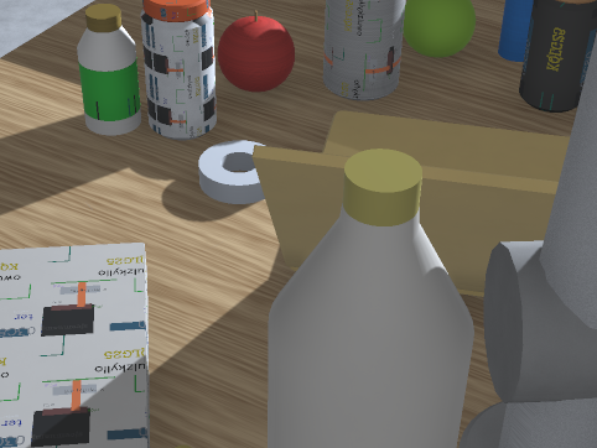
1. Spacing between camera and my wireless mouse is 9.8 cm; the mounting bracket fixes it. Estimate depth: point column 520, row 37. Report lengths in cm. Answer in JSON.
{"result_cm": 114}
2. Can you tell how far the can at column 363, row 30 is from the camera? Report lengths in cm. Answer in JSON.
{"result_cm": 104}
